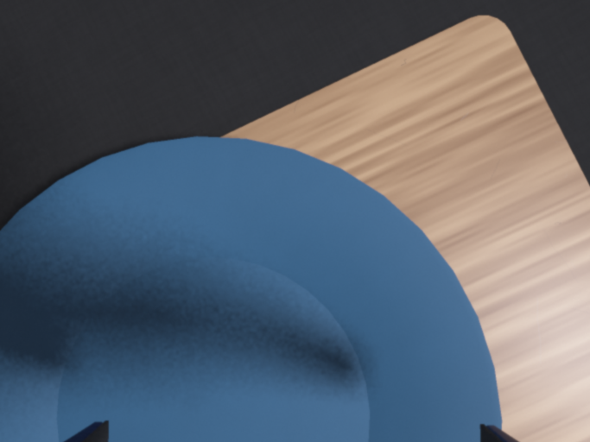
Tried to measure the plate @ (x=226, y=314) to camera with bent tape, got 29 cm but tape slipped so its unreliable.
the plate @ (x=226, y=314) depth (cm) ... 21.3
